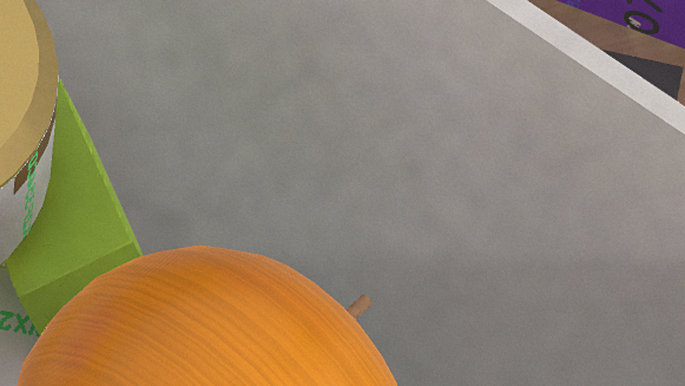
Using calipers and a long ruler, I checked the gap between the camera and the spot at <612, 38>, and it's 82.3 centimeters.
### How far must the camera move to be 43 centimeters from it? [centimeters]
39.3

